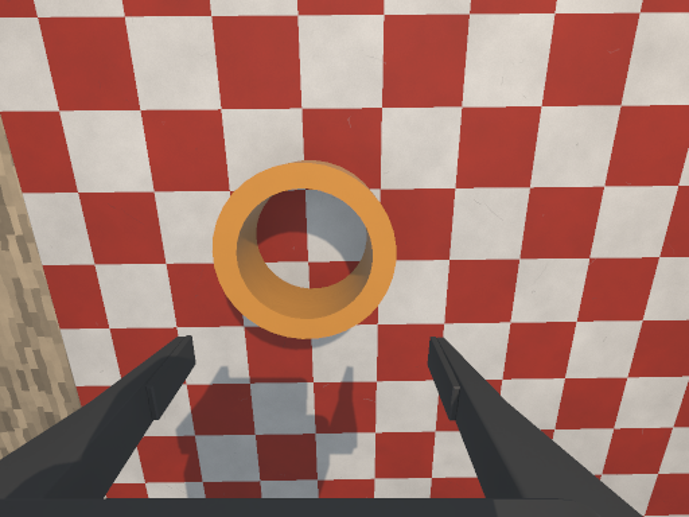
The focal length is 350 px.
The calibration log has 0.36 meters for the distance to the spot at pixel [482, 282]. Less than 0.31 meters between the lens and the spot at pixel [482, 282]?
no

